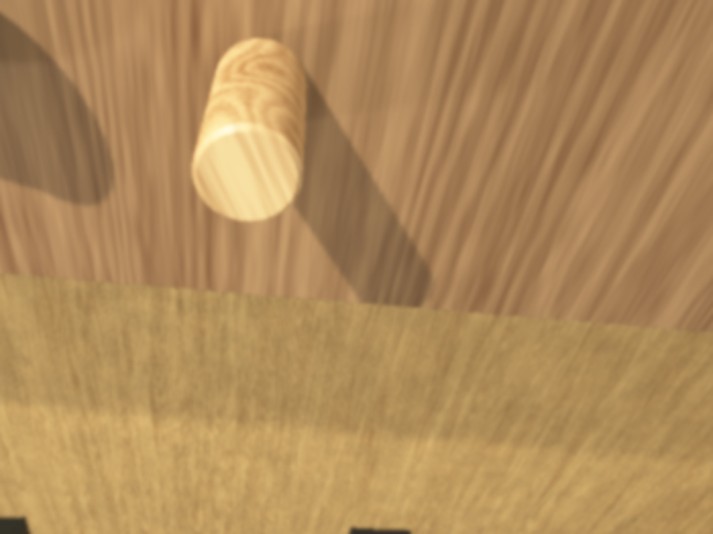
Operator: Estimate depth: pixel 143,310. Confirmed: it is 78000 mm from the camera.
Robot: I think there's been a mix-up: it looks like 1236 mm, not 78000 mm.
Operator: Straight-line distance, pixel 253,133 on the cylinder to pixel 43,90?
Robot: approximately 103 mm
